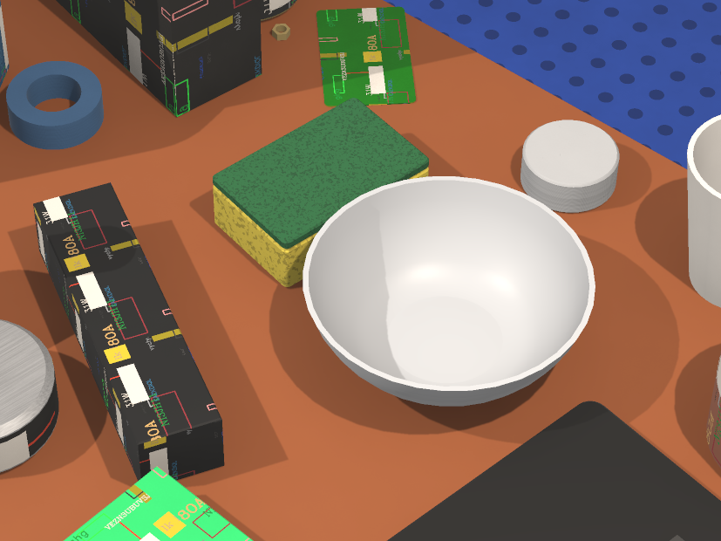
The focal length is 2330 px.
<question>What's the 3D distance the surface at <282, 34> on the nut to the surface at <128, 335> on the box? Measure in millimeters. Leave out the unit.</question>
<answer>284</answer>
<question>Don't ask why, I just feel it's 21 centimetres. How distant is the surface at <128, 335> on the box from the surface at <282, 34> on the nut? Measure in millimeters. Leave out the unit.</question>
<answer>284</answer>
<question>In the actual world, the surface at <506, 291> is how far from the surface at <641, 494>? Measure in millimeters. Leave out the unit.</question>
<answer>151</answer>
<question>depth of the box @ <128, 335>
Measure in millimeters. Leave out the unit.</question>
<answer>1197</answer>
